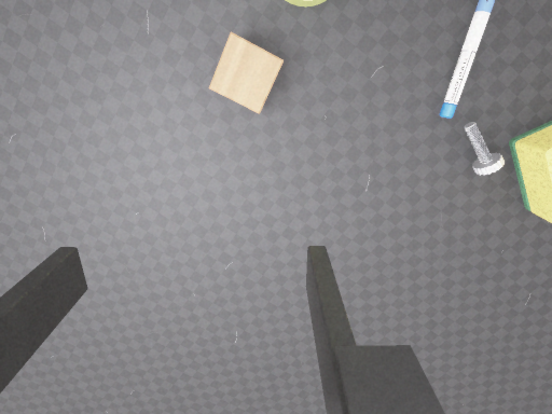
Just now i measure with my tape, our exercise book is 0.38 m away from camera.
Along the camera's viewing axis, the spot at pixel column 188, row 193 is 0.259 m out.
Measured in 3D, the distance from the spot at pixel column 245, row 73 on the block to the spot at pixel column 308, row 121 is 0.063 m.
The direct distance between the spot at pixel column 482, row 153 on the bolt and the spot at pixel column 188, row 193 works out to 0.22 m.
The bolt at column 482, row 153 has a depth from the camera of 0.233 m.
